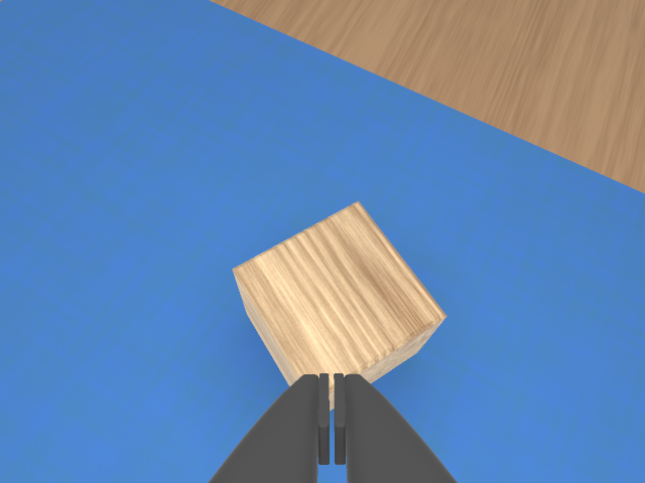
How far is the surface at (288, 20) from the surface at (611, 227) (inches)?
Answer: 7.4in
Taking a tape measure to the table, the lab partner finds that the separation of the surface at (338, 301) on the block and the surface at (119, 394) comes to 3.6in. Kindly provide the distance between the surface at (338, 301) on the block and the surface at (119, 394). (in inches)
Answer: 3.6in
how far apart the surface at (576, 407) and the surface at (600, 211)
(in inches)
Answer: 3.5in
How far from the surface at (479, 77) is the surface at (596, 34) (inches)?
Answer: 3in
